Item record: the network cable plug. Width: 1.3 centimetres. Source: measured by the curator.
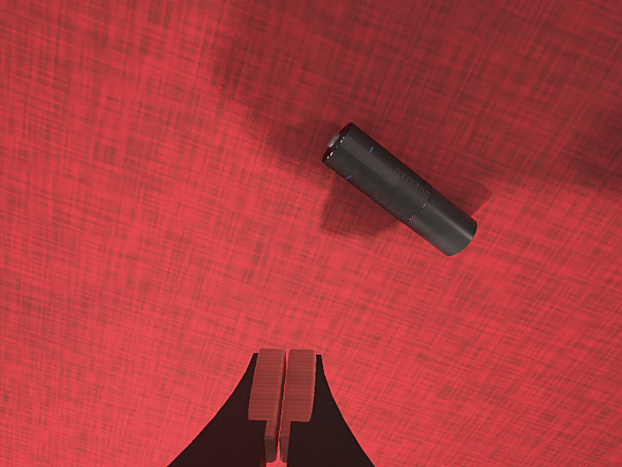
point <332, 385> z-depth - 18 centimetres
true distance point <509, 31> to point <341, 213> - 7 centimetres
